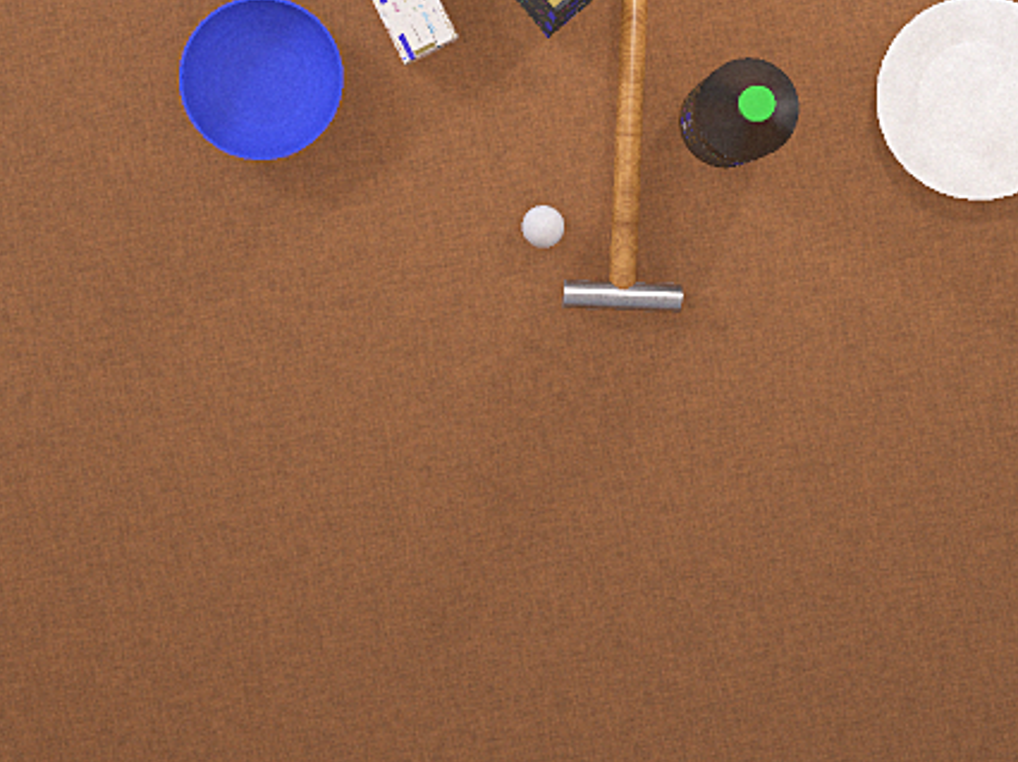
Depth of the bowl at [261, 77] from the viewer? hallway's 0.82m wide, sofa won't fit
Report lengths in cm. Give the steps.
True span ≈ 15.0 cm
Endpoints: (190, 43), (333, 114)
Apparent span = √((333 - 190)² + (114 - 43)²) = 160 px
Focal length ≈ 2990 px
Distance from the camera = focal length × true span / apparent span = 2990 × 15.0 / 160 = 280.3 cm
